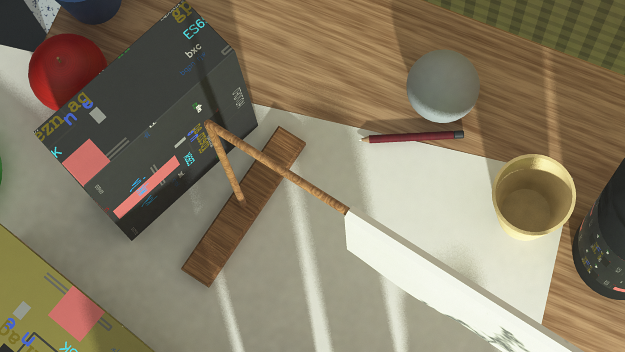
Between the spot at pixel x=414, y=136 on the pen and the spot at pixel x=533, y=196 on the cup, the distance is 0.12 m.
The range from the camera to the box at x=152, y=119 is 1.1 m.
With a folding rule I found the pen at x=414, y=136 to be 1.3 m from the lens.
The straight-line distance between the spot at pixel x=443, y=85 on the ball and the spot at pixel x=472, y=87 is 0.03 m.
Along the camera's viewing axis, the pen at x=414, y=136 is 1.3 m out.
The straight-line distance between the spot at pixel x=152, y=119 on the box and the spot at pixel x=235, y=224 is 0.21 m.
